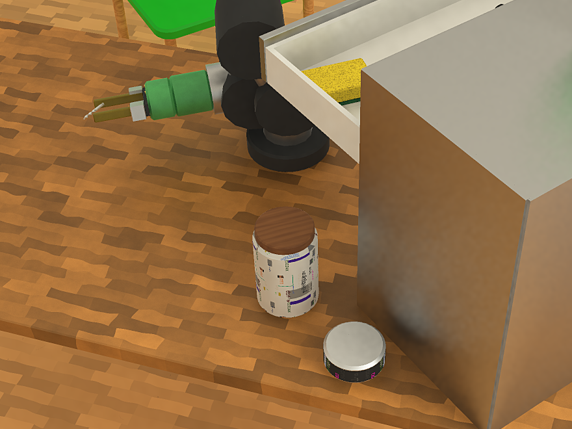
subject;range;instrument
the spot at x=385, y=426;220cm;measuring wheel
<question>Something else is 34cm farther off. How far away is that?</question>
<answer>Going by the figure you gave, it's 254cm.</answer>
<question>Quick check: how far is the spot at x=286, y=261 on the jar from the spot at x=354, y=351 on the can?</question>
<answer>Straight line: 14.9cm.</answer>
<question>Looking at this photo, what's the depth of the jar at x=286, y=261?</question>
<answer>139.8cm from the camera.</answer>
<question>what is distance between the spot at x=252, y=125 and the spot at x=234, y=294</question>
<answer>I get 30.2cm.</answer>
